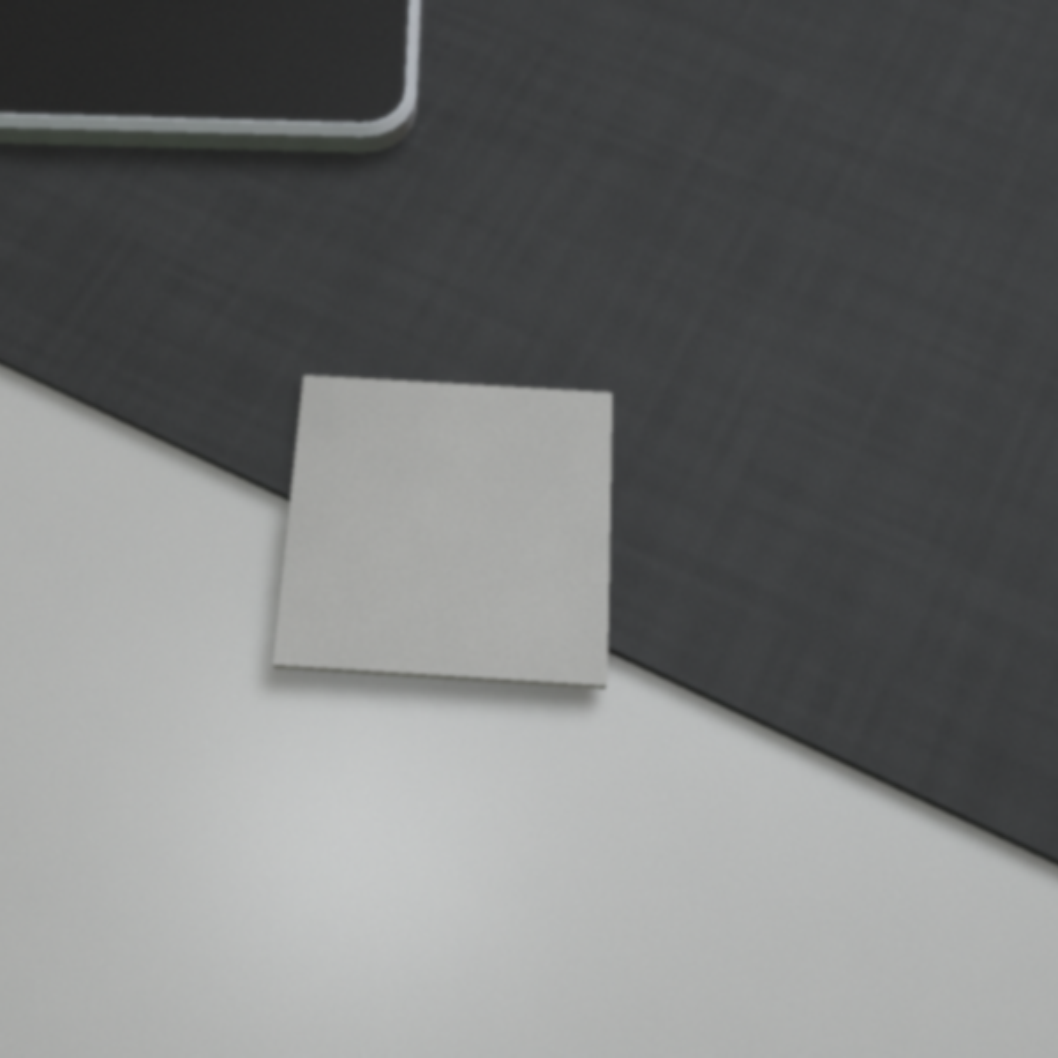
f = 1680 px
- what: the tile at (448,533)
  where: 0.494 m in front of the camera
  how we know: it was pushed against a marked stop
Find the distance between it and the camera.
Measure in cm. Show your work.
Distance ≈ 49.4 cm, as given
There's nothing to calculate: the depth is 49.4 cm.
